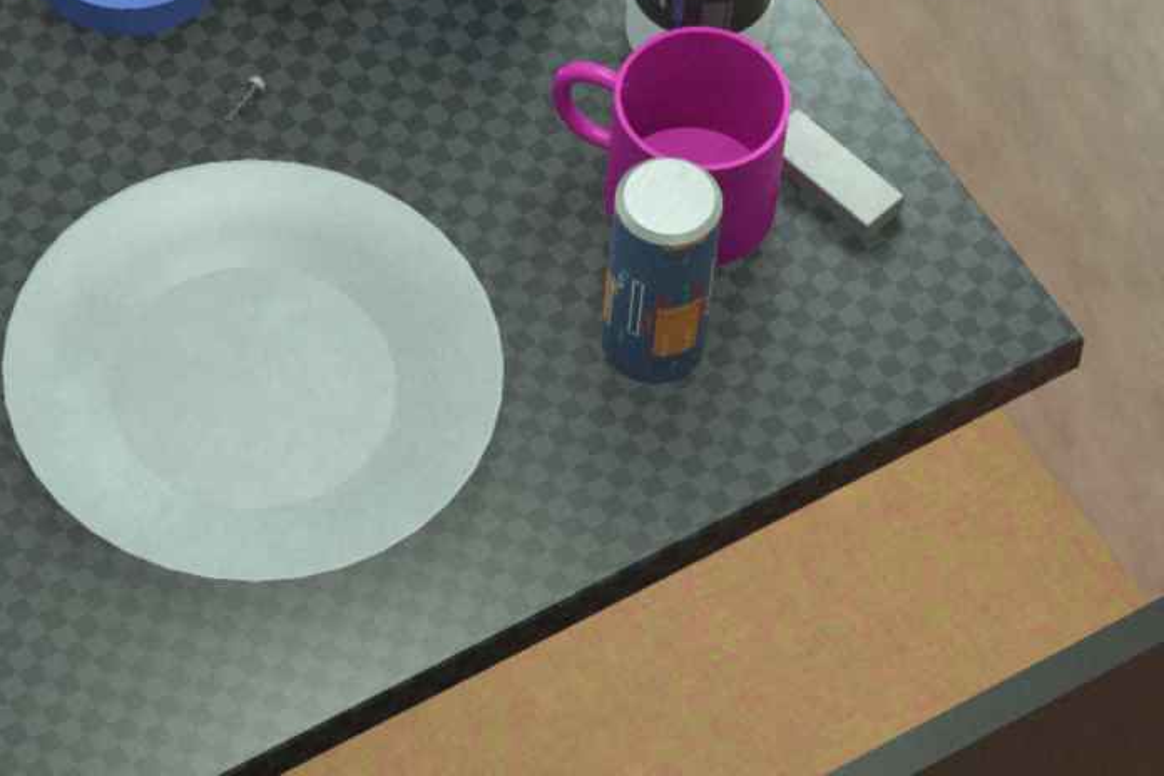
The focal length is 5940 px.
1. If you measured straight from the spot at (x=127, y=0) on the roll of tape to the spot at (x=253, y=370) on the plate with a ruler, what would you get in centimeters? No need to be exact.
Straight line: 23 cm.
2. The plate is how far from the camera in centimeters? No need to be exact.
Around 302 cm.
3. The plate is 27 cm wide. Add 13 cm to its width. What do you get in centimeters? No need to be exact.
It works out to 40 cm.
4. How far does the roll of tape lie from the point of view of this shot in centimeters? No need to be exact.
335 cm.
